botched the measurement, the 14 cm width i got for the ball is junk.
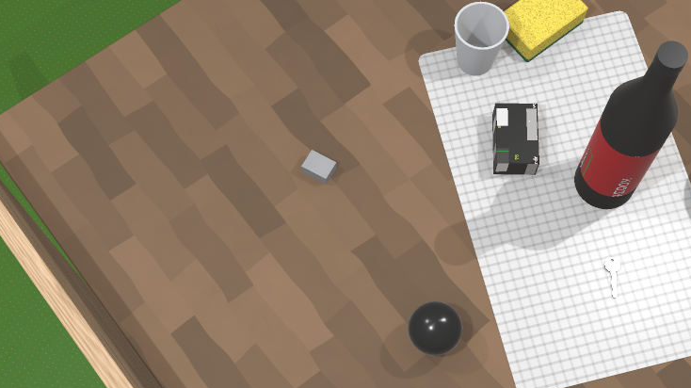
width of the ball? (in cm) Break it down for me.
Depth ~ 118.4 cm
Endpoints: (408, 328), (461, 328)
Size in the image = 461 - 408 = 53 px
Focal length ~ 1040 px
Physical size = depth * size in the image / focal length = 118.4 * 53 / 1040 = 6.0 cm
